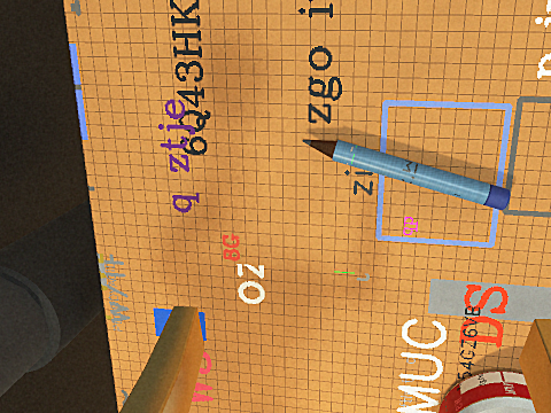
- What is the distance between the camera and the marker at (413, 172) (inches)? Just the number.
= 12.2
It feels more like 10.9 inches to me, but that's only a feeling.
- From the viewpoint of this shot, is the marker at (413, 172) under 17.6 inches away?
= Yes
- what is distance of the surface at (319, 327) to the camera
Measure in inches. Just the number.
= 14.6
